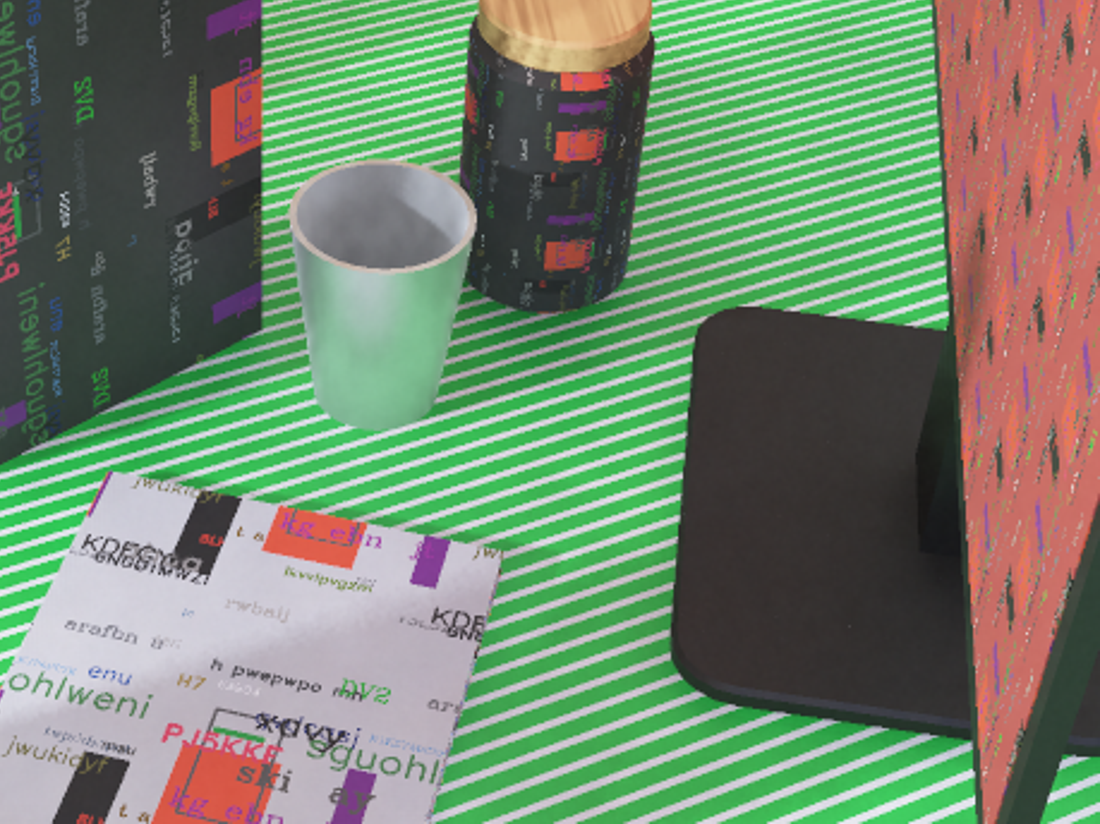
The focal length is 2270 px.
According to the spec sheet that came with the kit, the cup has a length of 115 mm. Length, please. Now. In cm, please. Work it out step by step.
Physical size ≈ 11.5 cm, as given
So the length is 11.5 cm.
